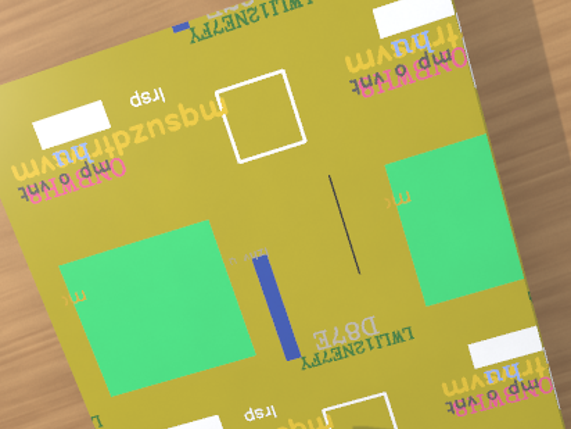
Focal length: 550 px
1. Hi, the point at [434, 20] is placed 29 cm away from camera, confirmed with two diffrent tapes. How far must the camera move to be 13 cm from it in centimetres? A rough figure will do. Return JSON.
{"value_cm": 16}
